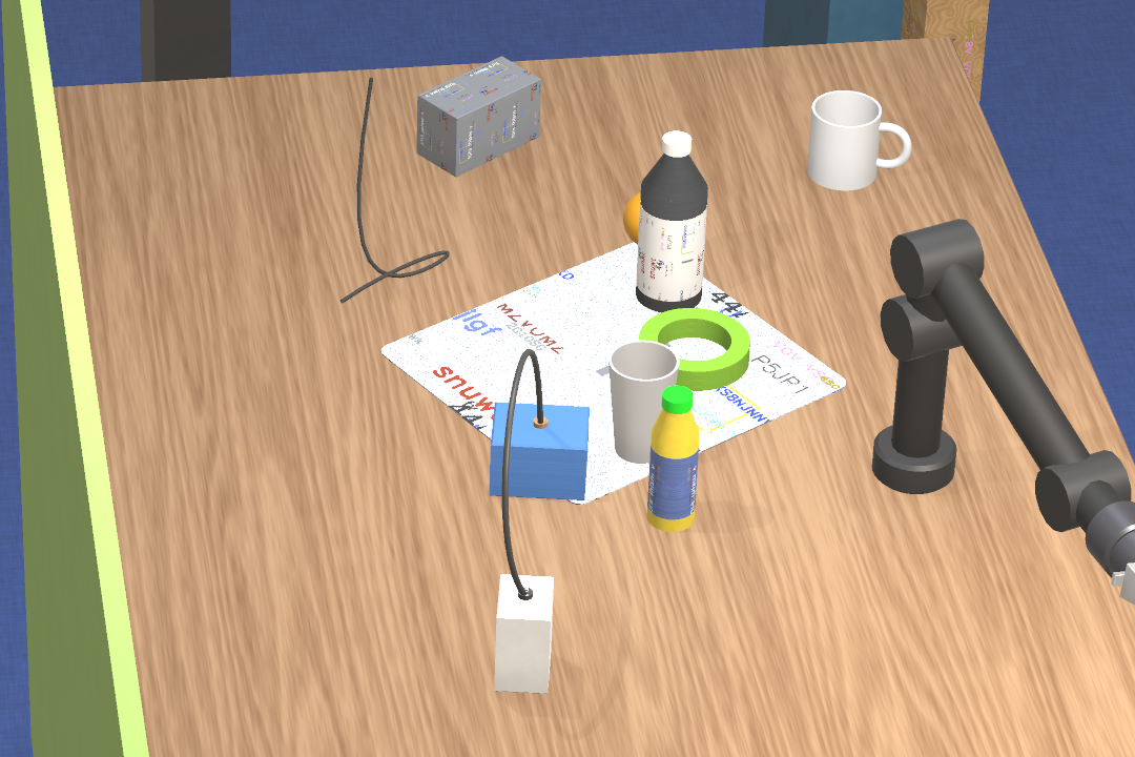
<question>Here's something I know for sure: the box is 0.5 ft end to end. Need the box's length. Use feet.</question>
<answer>0.5 ft</answer>
